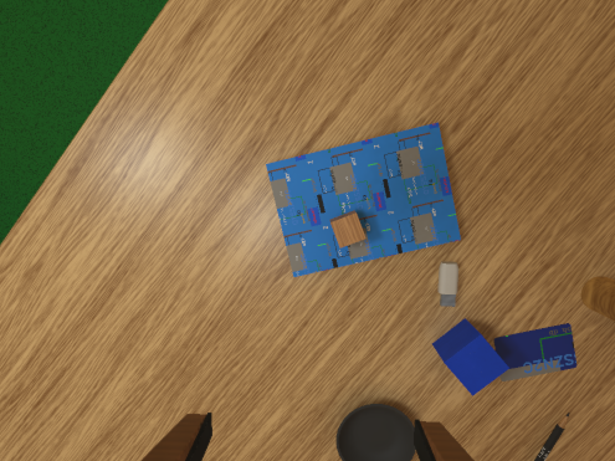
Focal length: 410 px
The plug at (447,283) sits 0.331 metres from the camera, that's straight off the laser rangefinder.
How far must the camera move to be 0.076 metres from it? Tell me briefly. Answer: Going by the figure you gave, it's 0.255 metres.
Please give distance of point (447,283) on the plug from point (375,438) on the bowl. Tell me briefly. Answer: Straight line: 0.153 metres.
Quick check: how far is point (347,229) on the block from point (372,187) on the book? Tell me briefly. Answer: I get 0.043 metres.
